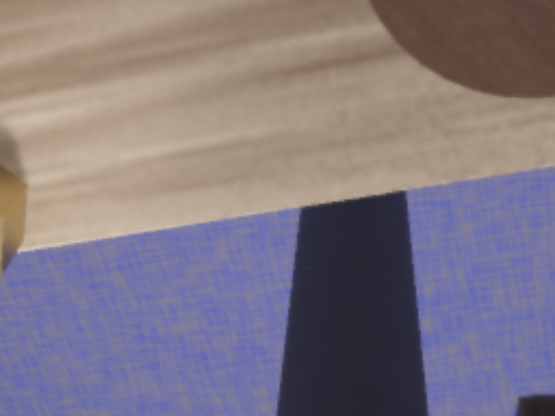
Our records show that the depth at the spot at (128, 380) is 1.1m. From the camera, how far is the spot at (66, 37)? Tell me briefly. 0.166m.
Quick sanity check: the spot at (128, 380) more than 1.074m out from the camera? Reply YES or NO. YES.
